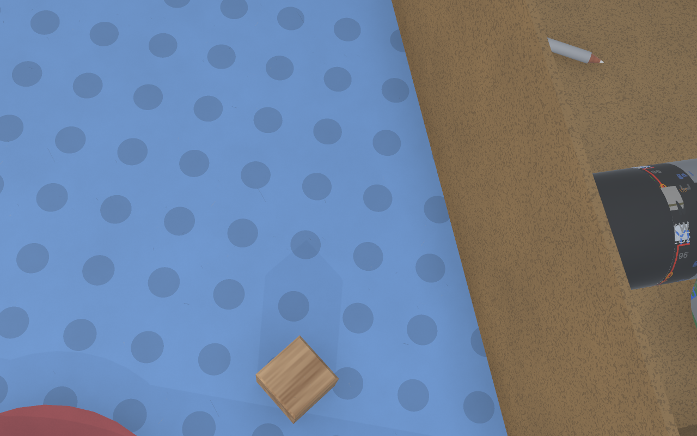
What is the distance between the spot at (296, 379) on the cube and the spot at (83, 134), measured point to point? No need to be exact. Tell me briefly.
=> 24 centimetres or so.
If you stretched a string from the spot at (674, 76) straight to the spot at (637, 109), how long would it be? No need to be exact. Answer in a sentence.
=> I get 5 centimetres.
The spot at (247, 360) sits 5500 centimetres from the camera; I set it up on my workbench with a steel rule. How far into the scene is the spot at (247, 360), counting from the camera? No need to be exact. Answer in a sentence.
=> About 54 centimetres, going by the photo. Is 5500 centimetres a typo?
